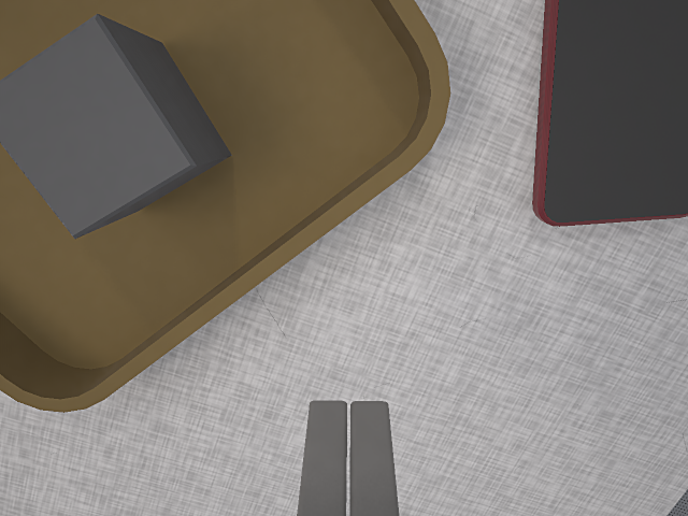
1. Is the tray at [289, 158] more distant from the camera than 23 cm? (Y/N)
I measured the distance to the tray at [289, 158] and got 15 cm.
N
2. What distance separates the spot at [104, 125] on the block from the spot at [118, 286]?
I get 8 cm.
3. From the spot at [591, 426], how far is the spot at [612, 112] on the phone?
It comes to 13 cm.
